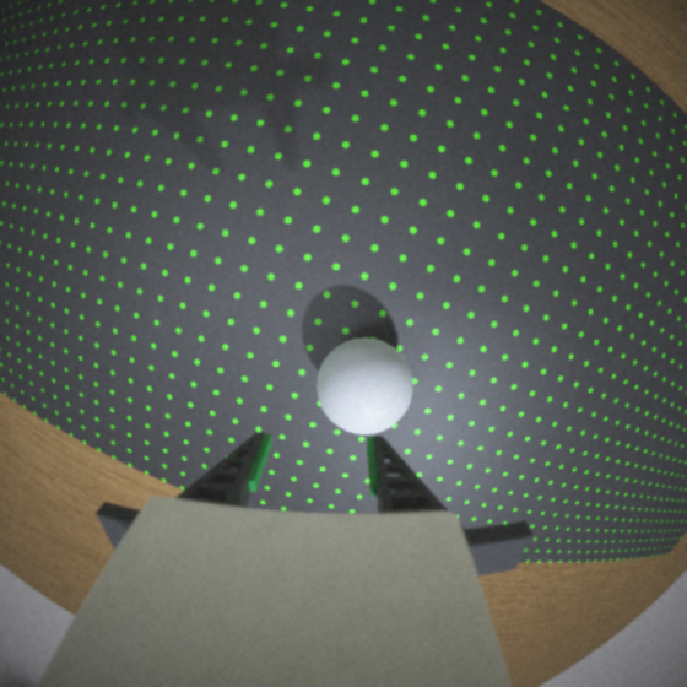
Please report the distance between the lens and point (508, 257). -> Point (508, 257) sits 9.5 in from the camera.
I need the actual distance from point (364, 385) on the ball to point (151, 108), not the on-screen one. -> From point (364, 385) on the ball to point (151, 108) it is 10.8 in.
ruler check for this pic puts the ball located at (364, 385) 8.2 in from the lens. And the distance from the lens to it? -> The distance from the camera to the ball located at (364, 385) is 8.2 in.
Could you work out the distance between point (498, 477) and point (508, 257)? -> The straight-line distance between point (498, 477) and point (508, 257) is 8.3 in.
